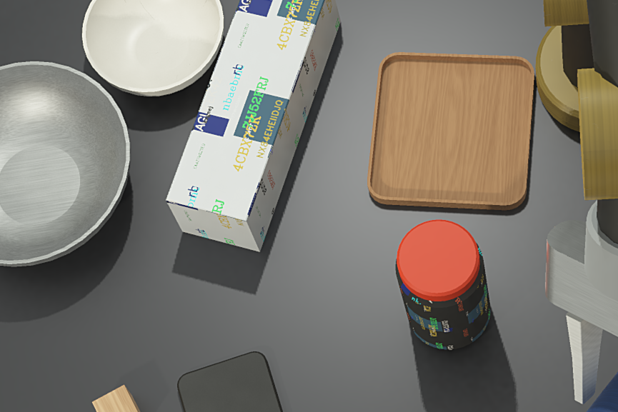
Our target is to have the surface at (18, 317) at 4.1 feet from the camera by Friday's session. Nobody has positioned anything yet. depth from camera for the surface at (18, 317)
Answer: Around 5.4 feet
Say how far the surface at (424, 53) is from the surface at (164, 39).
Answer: Around 0.7 feet
